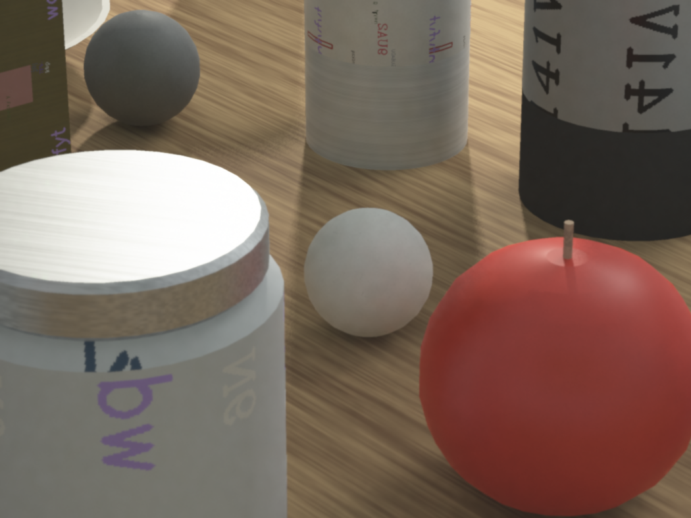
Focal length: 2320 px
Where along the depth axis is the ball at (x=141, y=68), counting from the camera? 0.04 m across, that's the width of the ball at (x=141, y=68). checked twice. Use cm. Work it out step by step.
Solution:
Real size ≈ 4.0 cm (from the question)
Endpoints: (83, 67), (199, 67)
Size in the image = 199 - 83 = 116 px
Depth = focal length × real size / size in the image = 2320 × 4.0 / 116 = 80.0 cm
